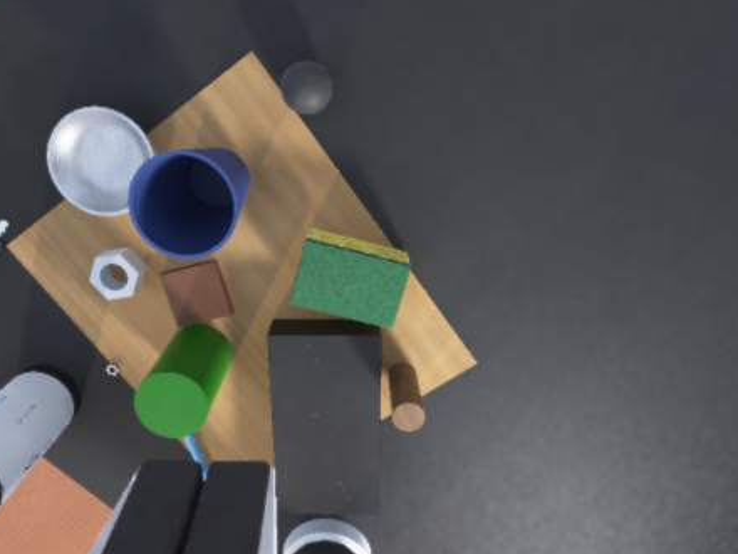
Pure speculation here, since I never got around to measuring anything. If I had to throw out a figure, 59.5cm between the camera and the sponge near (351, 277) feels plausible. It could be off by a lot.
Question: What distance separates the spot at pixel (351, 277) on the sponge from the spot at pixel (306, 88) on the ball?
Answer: Approximately 15.2cm.

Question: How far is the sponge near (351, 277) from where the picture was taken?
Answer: Approximately 45.8cm.

